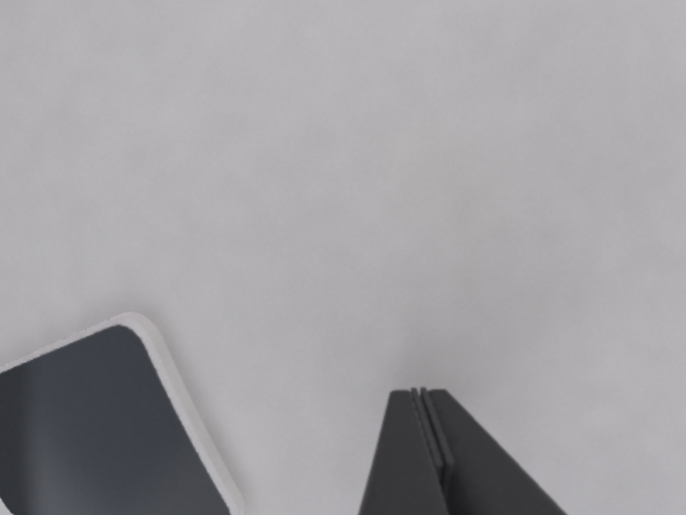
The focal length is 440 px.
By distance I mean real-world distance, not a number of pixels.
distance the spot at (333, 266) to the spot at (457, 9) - 6.9 centimetres
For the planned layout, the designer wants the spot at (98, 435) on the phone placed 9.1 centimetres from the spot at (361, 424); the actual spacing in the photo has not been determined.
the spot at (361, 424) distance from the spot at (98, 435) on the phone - 9 centimetres
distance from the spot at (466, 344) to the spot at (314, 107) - 6.7 centimetres
